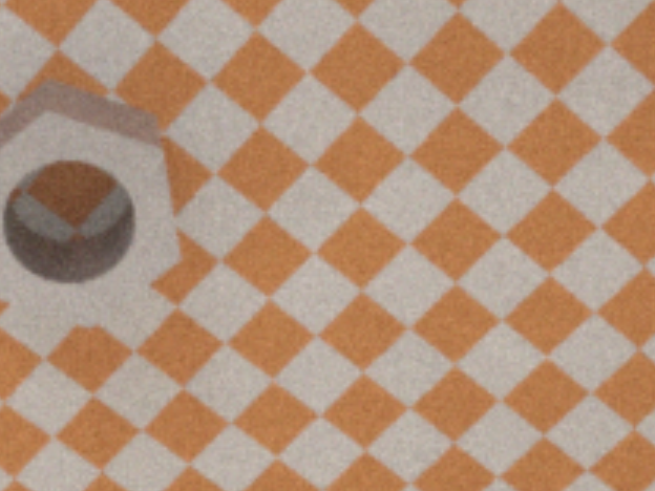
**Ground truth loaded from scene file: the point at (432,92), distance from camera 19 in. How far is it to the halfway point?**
9.5 in.

